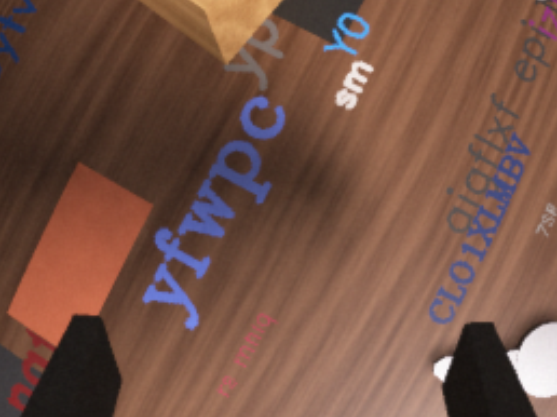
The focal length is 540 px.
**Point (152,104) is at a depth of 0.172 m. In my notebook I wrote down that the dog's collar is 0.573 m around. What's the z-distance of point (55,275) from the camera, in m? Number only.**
0.171

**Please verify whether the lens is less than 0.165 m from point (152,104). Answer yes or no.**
No.

